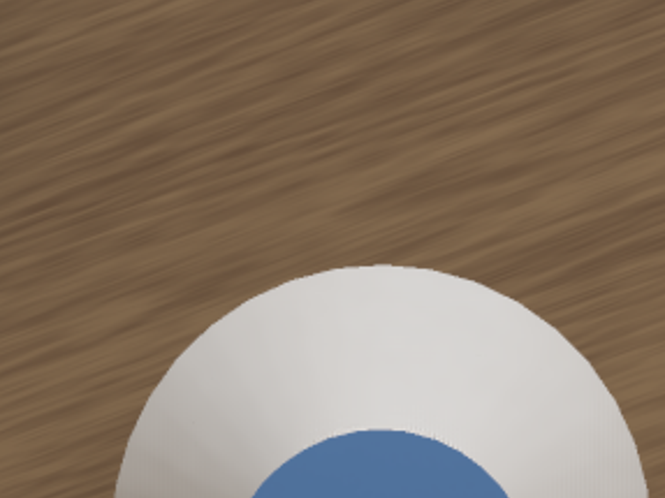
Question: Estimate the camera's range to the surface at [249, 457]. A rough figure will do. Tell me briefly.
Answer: Maybe 32 cm.

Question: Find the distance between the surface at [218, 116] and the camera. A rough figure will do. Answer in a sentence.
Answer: It's 55 cm away.

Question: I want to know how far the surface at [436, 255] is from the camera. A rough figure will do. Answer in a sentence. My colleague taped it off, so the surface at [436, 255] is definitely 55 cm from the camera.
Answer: The answer is 55 cm.

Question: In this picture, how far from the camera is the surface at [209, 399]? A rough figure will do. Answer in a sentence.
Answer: It's 34 cm away.

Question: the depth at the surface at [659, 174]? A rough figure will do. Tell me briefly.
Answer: Depth: 55 cm.

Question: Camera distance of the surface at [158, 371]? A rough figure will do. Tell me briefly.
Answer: Depth: 55 cm.

